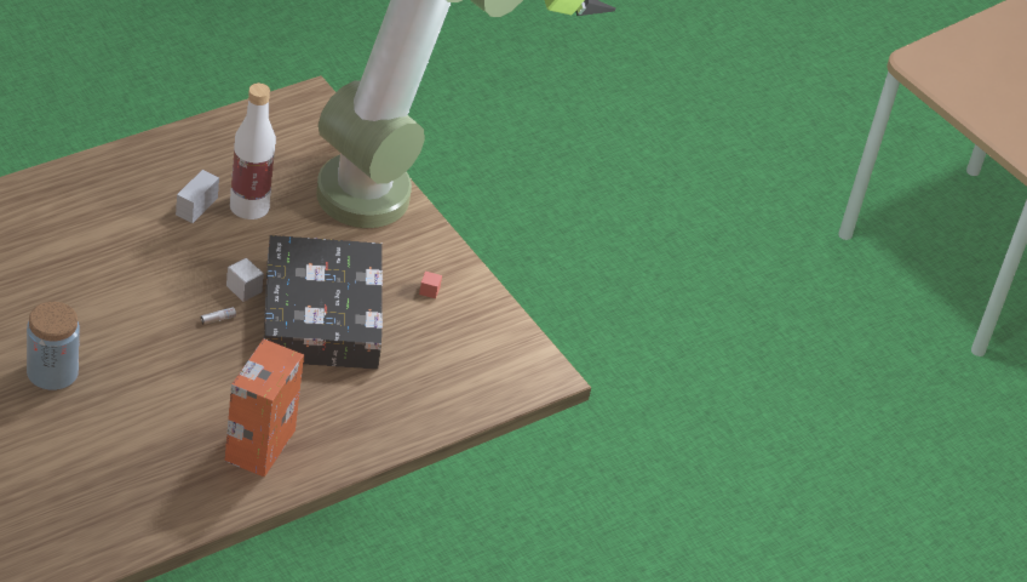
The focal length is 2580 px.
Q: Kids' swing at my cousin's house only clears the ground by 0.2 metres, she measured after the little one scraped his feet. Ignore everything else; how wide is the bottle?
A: 0.06 metres
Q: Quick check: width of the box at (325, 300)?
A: 0.17 metres
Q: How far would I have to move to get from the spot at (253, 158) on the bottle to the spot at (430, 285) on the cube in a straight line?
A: 0.32 metres
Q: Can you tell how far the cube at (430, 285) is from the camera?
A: 3.82 metres
